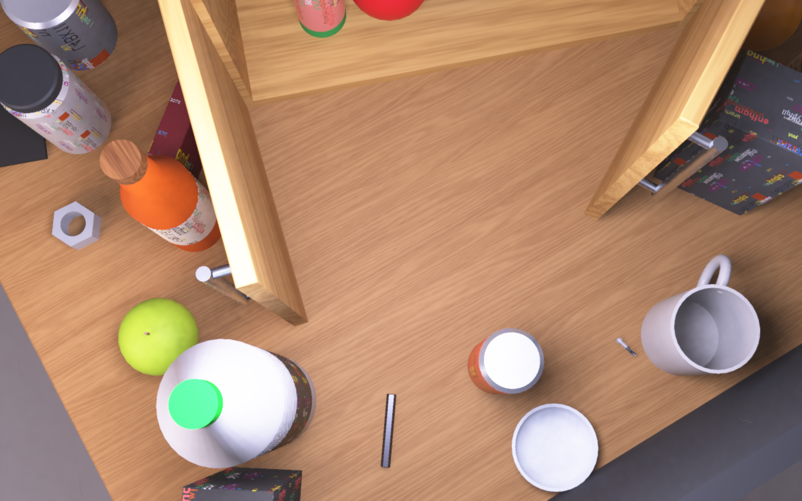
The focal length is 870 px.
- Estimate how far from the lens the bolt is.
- Close to 835 millimeters.
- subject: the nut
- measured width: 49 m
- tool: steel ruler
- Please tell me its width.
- It looks closer to 49 millimeters, so I'd double-check that 49 m.
